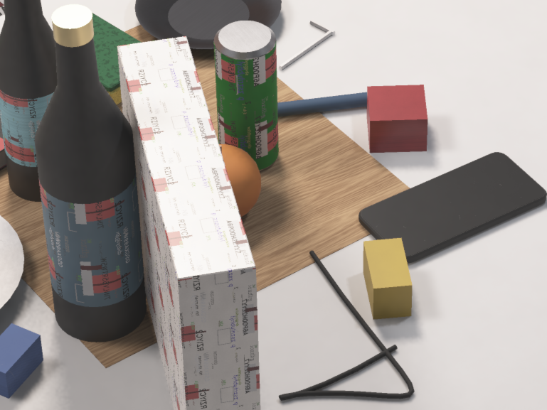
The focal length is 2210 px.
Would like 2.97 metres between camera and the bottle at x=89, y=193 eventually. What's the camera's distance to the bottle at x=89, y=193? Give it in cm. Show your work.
Actual size ≈ 7.5 cm
Opposite edges: (38, 177), (135, 169)
Size in the image = √((135 - 38)² + (177 - 169)²) = 97 px
Depth = focal length · actual size / size in the image = 2210 · 7.5 / 97 = 170.9 cm
